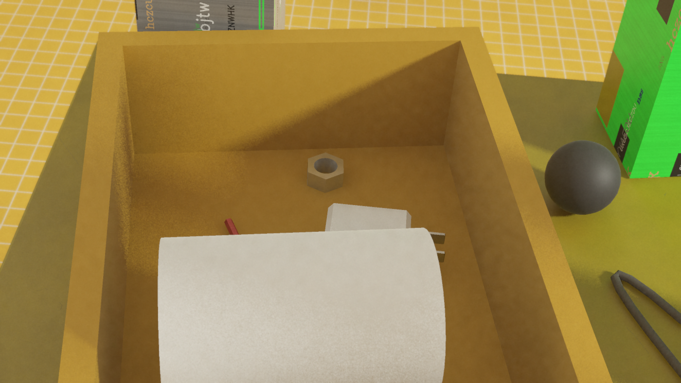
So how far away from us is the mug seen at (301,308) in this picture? 14.4 inches
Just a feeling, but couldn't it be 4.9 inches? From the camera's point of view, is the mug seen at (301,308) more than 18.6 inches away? No
